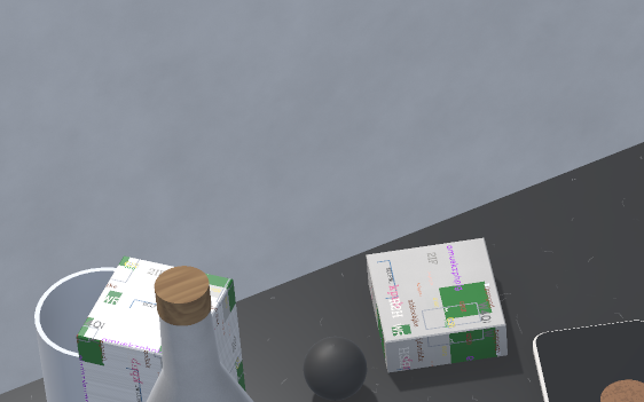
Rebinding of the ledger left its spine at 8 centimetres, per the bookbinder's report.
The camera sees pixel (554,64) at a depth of 332 centimetres.
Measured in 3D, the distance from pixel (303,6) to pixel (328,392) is 44 centimetres.
